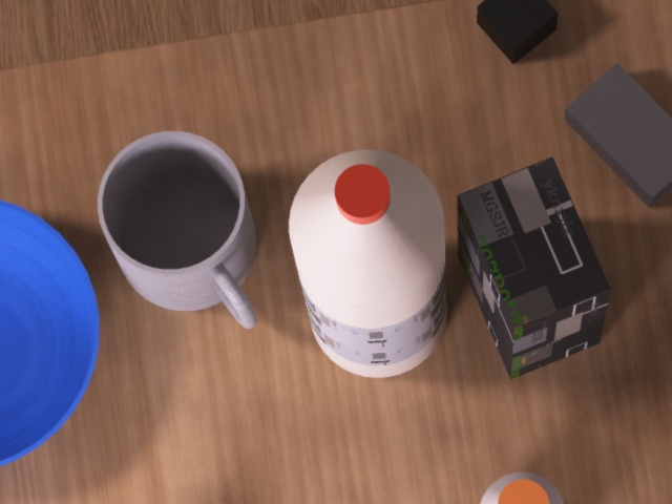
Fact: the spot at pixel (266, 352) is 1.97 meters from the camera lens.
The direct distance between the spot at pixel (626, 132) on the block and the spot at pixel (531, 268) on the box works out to 0.19 meters.
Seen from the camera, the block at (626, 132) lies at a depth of 1.96 meters.
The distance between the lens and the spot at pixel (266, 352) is 1.97 meters.
